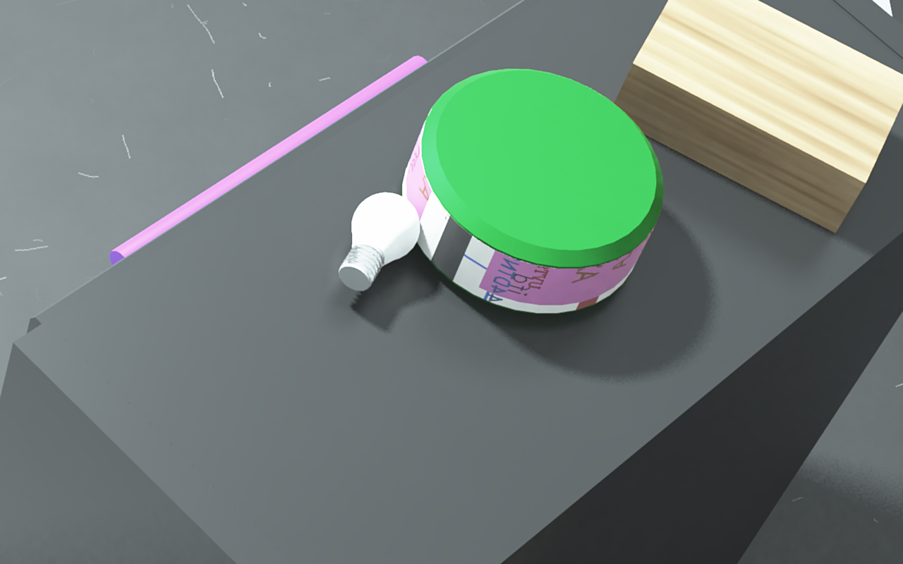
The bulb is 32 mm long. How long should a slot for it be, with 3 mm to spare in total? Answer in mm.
35 mm
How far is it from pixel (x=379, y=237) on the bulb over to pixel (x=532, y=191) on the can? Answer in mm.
50 mm
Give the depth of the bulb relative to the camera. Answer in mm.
846 mm
